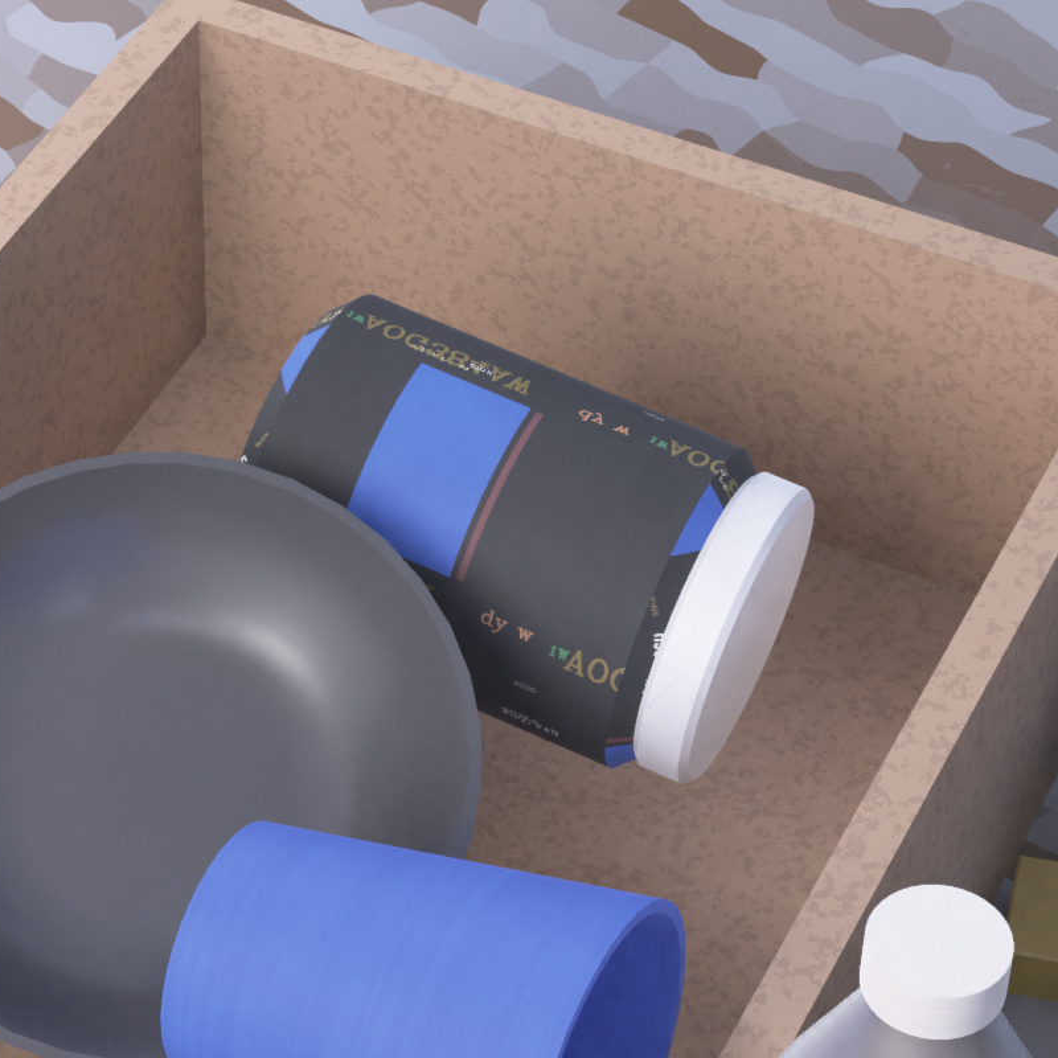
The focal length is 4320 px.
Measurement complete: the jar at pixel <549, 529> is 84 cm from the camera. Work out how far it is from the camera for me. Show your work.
Distance from the camera ≈ 84.0 cm (your figure)
Answer: 84.0 cm
